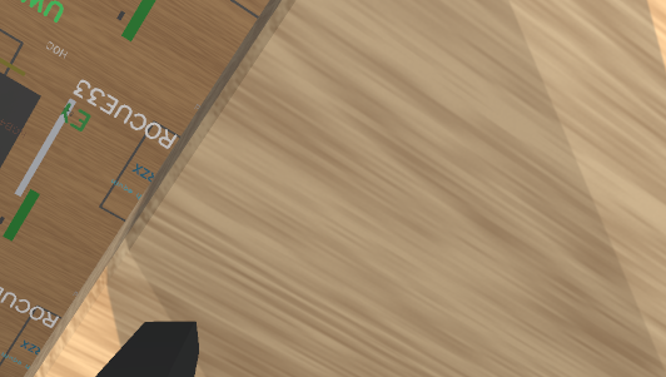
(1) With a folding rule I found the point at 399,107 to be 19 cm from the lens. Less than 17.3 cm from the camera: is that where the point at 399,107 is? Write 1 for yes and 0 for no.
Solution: 0
